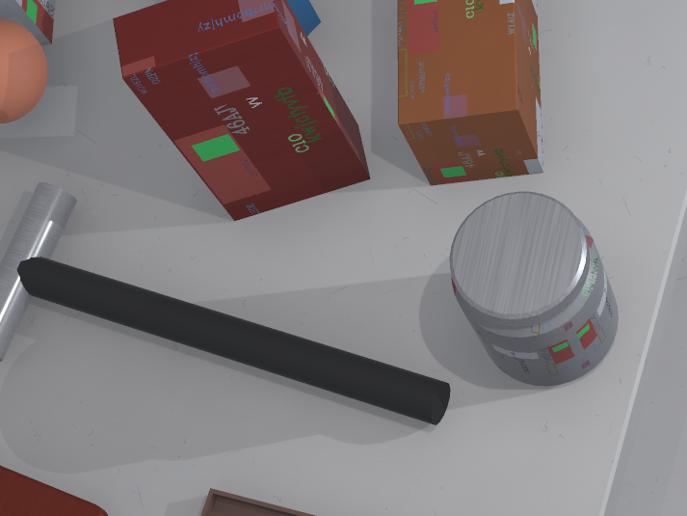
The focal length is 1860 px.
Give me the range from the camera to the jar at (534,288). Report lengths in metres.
0.946 metres.

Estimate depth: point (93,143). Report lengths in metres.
1.178 metres.

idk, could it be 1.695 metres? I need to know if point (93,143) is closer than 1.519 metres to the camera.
Yes.

